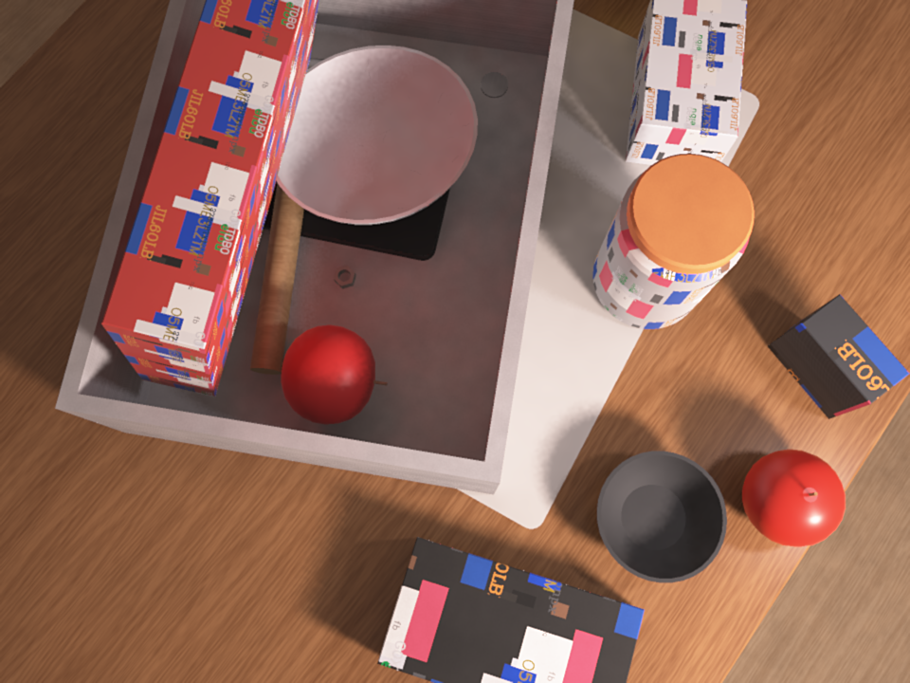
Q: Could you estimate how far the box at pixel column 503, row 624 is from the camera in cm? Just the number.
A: 61
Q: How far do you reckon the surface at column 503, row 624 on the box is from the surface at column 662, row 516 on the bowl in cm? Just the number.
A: 15
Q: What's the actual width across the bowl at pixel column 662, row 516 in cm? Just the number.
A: 10
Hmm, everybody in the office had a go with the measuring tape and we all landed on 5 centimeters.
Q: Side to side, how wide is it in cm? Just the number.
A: 5
